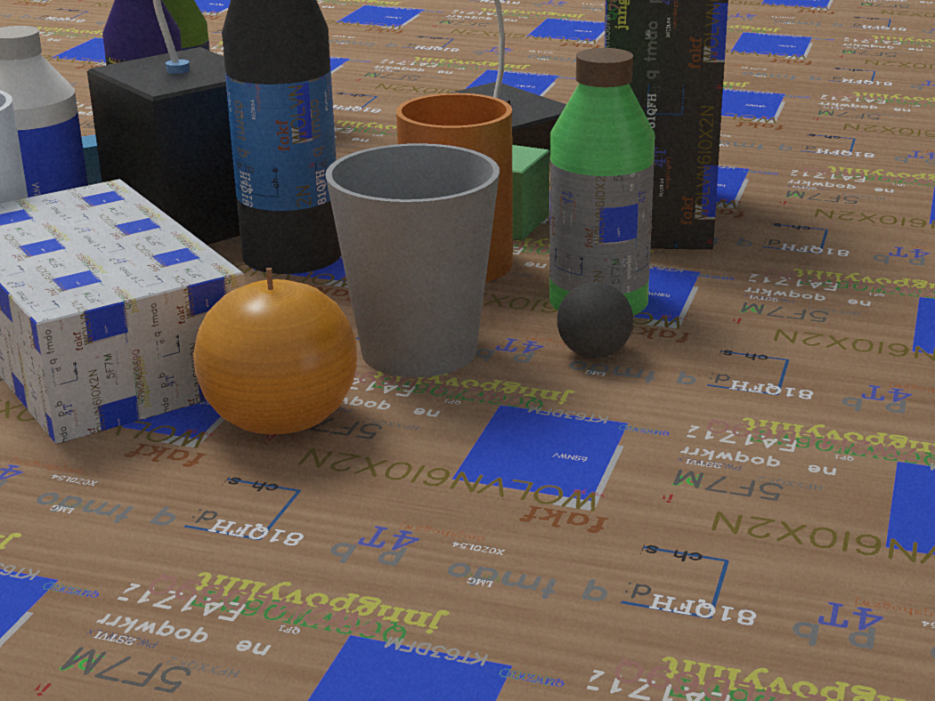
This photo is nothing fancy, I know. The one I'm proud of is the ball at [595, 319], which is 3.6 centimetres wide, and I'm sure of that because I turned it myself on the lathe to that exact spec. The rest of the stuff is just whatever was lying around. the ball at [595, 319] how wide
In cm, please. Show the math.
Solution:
True size ≈ 3.6 cm (your figure)
So the width is 3.6 cm.
